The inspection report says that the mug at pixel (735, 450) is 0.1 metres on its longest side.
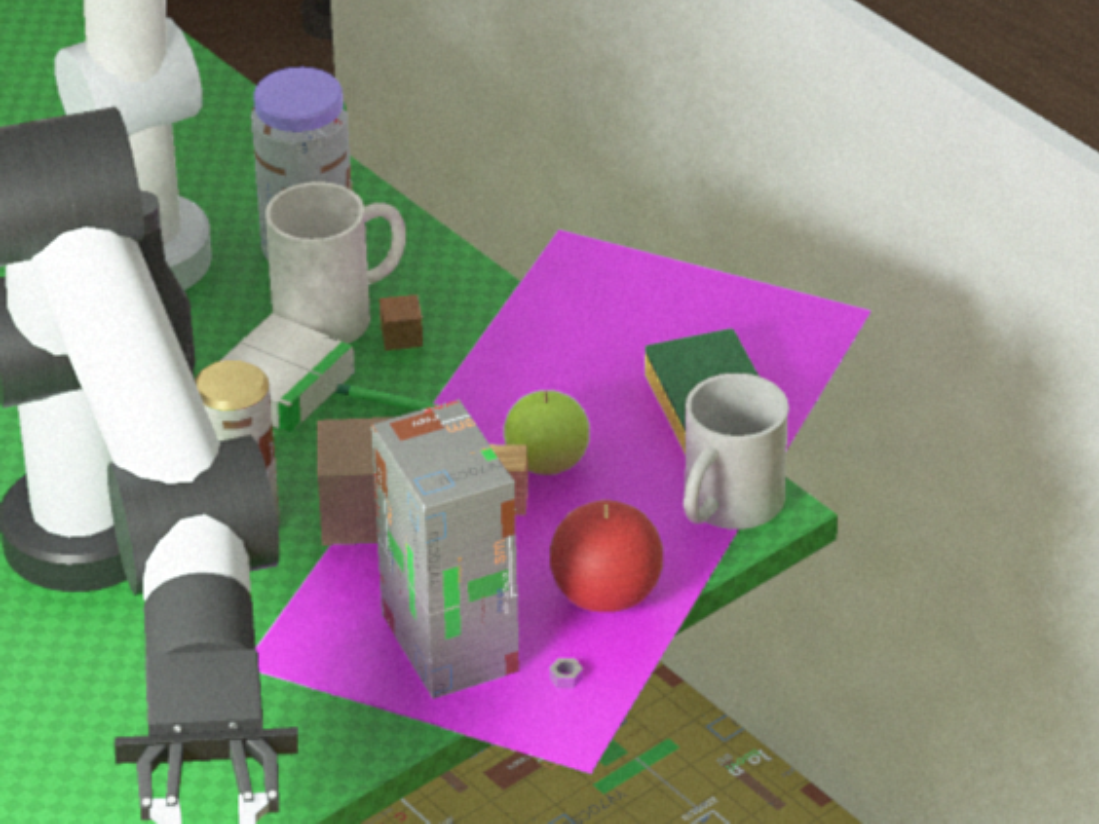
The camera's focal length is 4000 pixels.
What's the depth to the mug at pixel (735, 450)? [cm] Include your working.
Actual size ≈ 10.0 cm (your figure)
Edges: (734, 526), (737, 374)
Apparent size = sqrt((737 - 734)^2 + (526 - 374)^2) = 152 px
Distance from the camera = focal length * actual size / apparent size = 4000 * 10.0 / 152 = 263.2 cm
